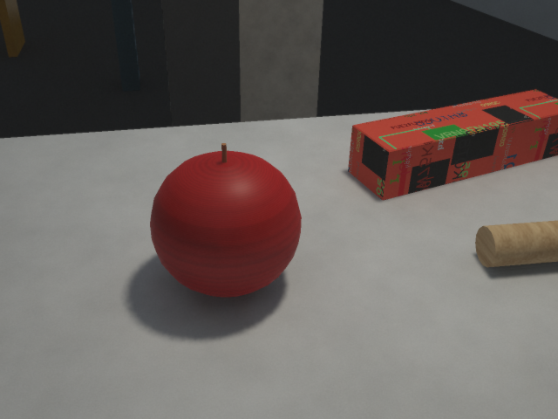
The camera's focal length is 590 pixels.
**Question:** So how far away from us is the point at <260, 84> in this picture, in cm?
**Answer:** 199.1 centimeters.

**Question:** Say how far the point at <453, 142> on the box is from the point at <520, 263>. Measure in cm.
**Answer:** 10.9 centimeters.

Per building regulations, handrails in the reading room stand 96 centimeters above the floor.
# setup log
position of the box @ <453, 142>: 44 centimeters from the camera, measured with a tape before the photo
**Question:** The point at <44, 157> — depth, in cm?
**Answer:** 48.5 centimeters.

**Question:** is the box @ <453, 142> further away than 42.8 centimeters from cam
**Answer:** Yes.

